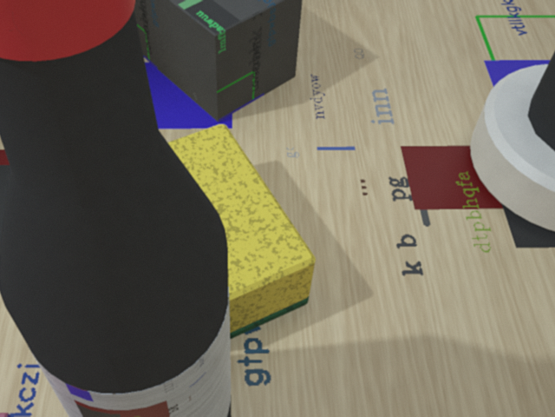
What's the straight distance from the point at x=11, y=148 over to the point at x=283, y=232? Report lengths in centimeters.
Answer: 18.5
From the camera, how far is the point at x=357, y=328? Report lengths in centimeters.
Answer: 31.3
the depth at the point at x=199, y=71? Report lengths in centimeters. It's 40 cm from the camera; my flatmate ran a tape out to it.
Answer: 40
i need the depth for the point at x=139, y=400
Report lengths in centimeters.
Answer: 18.6
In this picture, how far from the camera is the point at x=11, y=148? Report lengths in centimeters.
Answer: 12.9
